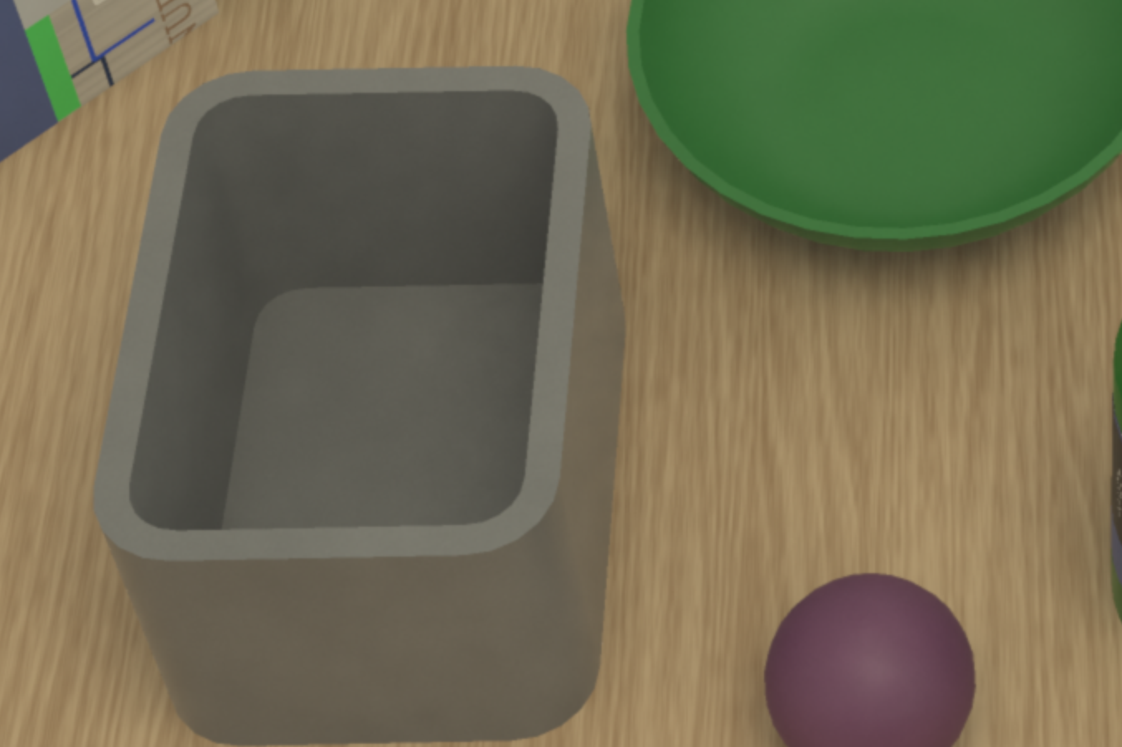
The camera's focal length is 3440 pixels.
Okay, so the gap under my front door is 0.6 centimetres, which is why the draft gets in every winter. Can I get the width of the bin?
approximately 11 centimetres

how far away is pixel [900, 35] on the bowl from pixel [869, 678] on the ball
approximately 20.1 centimetres

